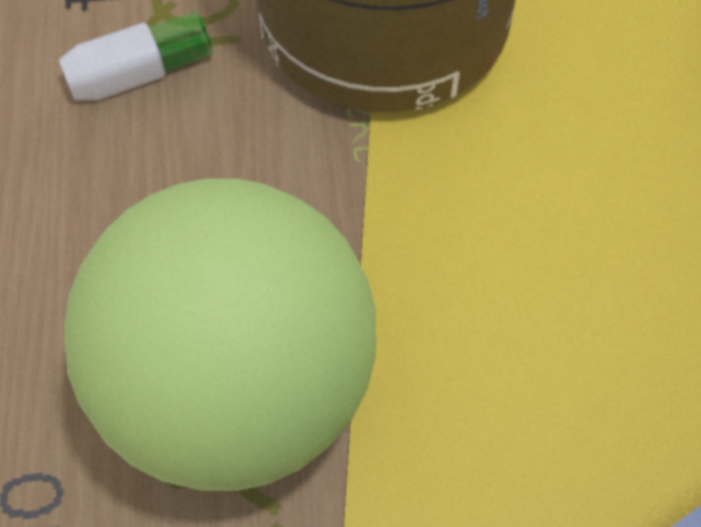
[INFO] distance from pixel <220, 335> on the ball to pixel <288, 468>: 3.7 cm
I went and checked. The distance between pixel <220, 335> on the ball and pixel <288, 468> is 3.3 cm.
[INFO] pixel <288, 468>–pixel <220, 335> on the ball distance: 3.3 cm
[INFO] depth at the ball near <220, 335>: 17.6 cm
